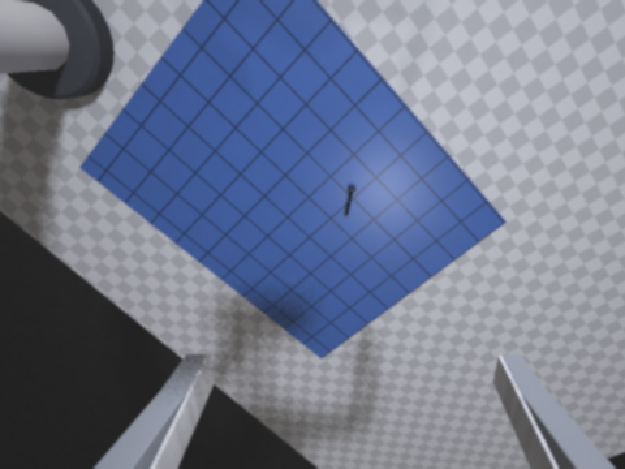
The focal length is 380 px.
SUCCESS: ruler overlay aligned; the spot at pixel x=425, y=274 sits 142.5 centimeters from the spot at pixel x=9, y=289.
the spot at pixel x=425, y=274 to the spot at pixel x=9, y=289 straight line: 142.5 centimeters.
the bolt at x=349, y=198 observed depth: 35 centimeters.
